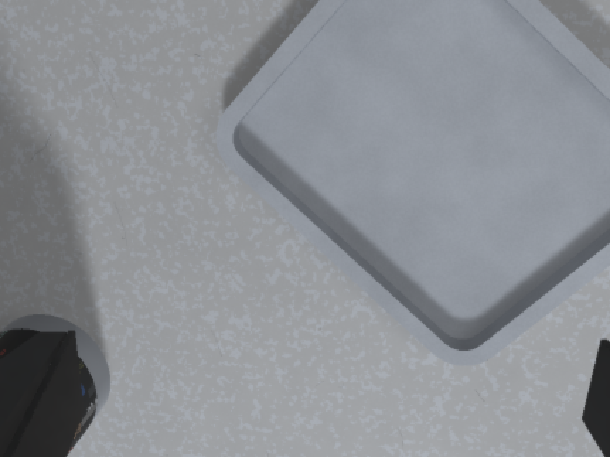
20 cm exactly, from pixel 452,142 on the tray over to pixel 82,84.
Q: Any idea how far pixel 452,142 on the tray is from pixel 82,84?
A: 20 cm
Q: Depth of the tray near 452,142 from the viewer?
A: 33.6 cm
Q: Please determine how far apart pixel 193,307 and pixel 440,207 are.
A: 15.6 cm
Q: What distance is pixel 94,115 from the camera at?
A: 36.6 cm
